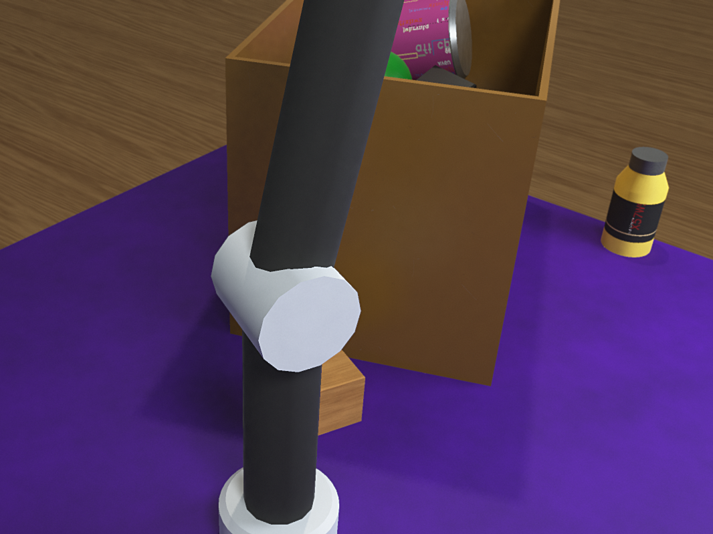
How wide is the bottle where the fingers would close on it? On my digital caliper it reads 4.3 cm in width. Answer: 4.3 cm wide.
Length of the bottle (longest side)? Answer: It's 9.7 cm long.
